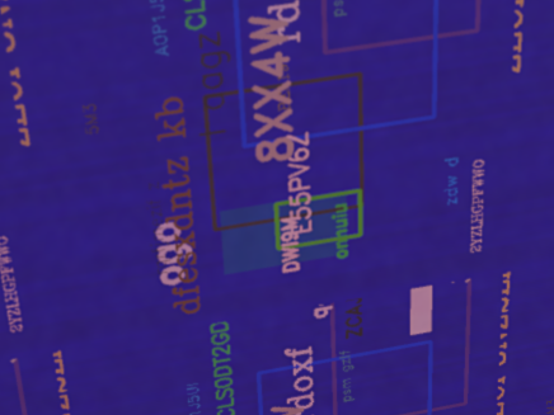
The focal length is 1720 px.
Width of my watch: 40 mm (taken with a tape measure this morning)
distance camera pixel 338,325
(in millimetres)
194
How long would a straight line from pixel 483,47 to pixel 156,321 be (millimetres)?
46
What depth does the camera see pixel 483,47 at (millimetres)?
177
